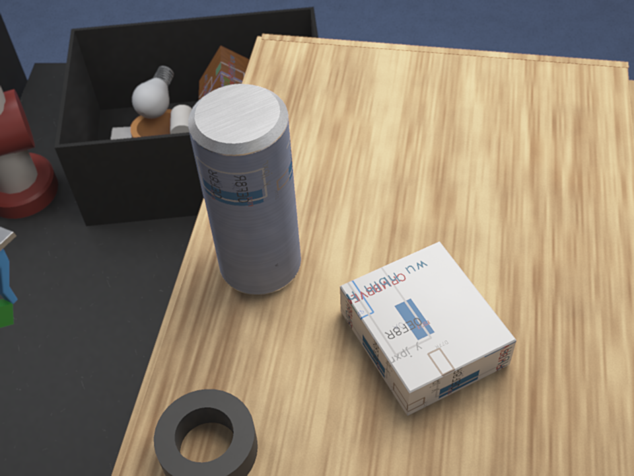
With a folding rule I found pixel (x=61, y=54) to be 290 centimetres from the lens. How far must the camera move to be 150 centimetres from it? It works out to 140 centimetres.
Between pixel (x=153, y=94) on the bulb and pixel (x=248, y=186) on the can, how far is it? 86.4 centimetres
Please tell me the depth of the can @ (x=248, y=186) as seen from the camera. The camera is 45.6 centimetres from the can @ (x=248, y=186).
